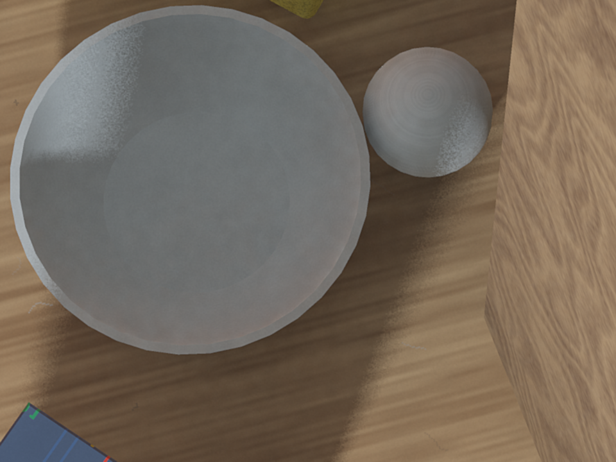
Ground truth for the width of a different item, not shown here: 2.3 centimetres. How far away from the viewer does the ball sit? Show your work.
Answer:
True size: about 4.2 cm
Endpoints: (363, 106), (491, 118)
Size in pixels = sqrt((491 - 363)^2 + (118 - 106)^2) = 129 px
Focal length: about 3180 px
Depth = focal length * true size / size in pixels = 3180 * 4.2 / 129 = 103.5 cm
